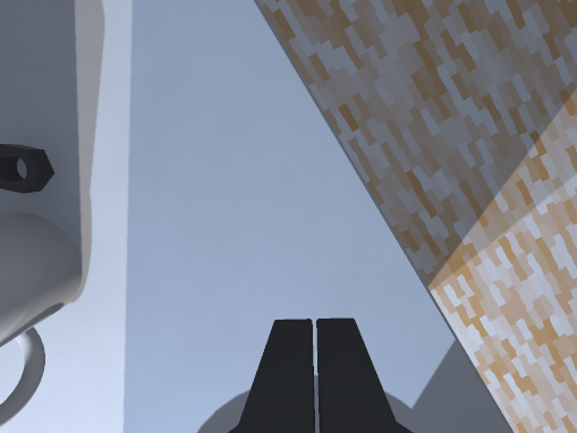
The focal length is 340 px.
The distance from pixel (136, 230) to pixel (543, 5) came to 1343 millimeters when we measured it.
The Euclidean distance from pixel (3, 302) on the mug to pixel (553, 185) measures 1403 millimeters.
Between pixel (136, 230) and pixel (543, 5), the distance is 1343 millimeters.
